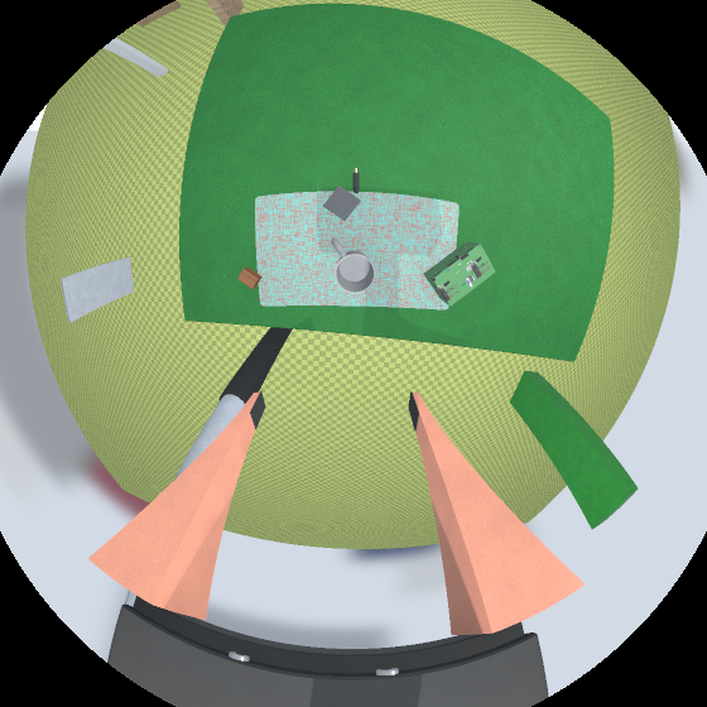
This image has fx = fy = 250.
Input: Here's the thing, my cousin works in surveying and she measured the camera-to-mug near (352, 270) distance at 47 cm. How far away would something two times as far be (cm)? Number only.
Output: 94
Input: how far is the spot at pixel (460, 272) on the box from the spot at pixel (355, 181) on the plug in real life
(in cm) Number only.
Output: 26.1
